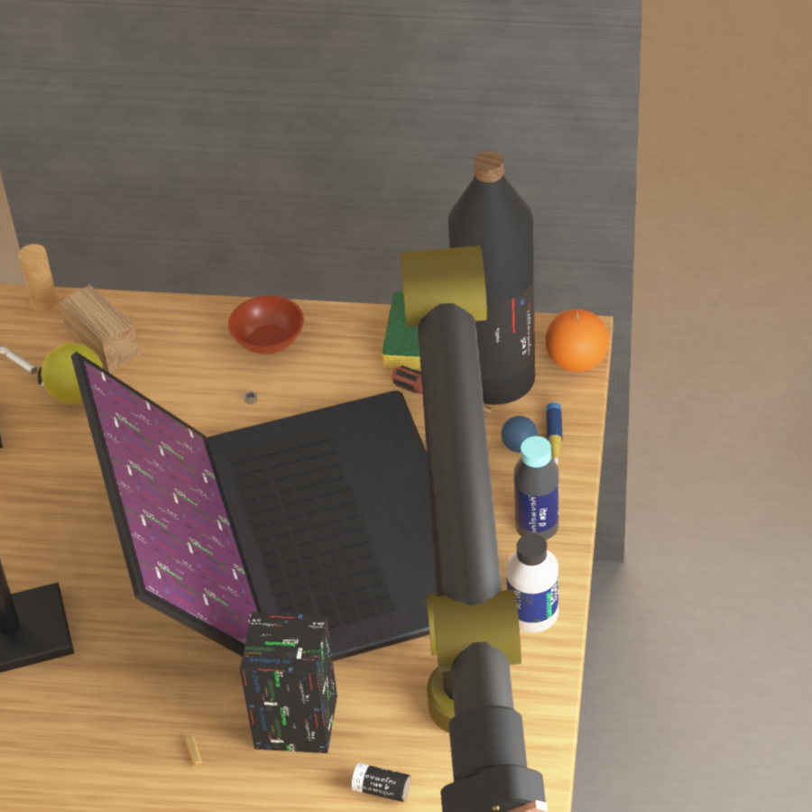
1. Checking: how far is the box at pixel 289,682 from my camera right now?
1.92 metres.
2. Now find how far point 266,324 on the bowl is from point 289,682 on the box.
0.6 metres.
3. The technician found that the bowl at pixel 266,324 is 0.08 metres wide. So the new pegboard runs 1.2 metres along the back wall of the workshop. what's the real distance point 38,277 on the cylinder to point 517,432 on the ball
0.57 metres.
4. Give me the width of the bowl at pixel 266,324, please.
0.08 metres.
